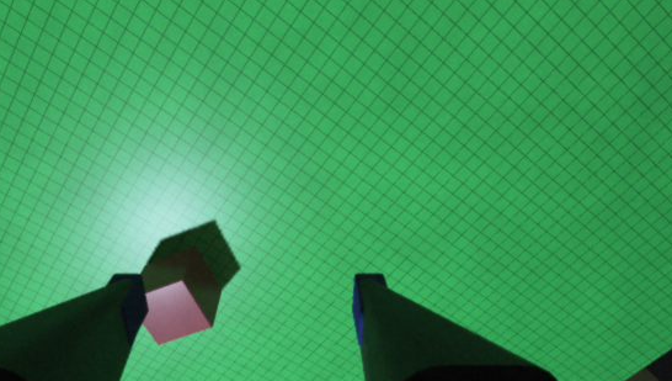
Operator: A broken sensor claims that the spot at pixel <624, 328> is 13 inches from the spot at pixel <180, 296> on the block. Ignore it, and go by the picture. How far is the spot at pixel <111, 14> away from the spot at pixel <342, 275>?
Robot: ~8.7 inches
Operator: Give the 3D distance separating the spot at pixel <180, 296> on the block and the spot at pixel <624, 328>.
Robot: Just about 13.6 inches.
